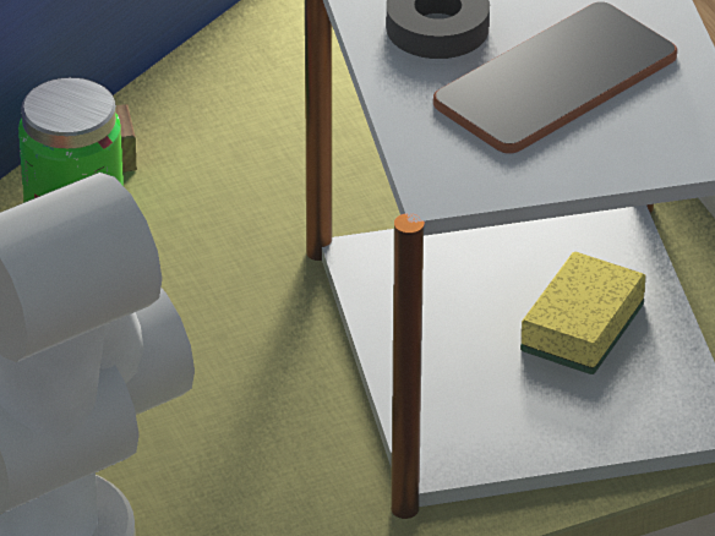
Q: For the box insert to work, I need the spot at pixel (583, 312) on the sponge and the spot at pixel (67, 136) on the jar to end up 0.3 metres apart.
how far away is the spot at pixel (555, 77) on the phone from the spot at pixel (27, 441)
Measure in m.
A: 0.42 metres
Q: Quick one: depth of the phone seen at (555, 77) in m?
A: 2.66 metres
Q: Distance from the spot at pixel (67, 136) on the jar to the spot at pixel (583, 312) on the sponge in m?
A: 0.39 metres
